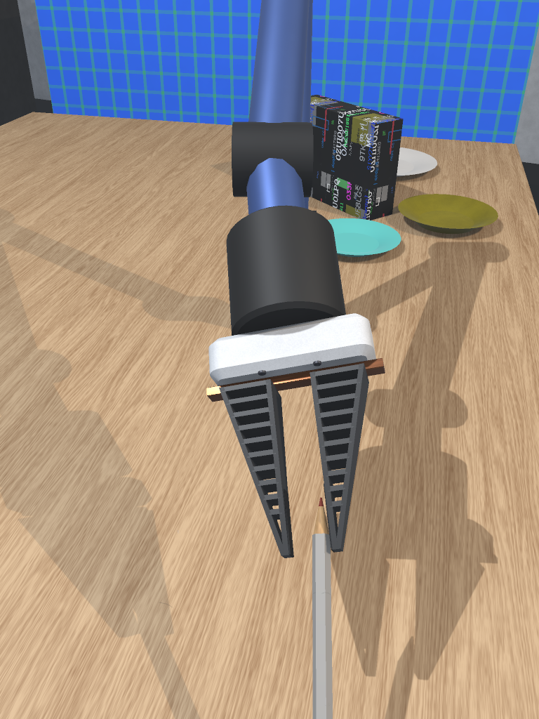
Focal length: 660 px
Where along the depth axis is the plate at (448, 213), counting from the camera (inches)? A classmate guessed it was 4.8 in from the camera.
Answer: 42.6 in
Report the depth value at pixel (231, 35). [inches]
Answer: 62.2 in
